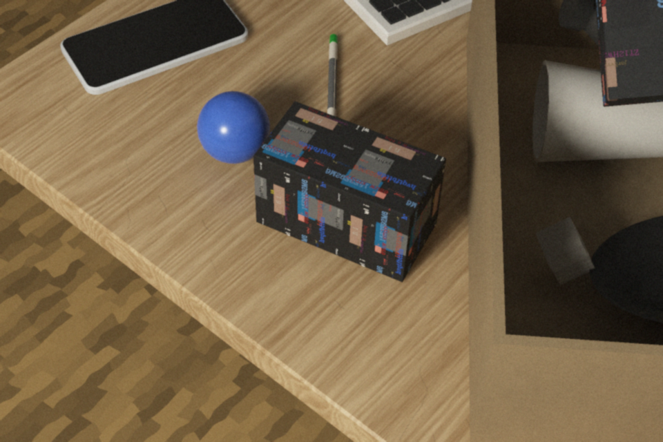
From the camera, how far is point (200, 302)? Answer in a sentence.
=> The range from the camera to point (200, 302) is 82.4 centimetres.
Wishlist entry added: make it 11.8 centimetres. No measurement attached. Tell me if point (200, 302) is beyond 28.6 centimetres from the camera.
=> yes
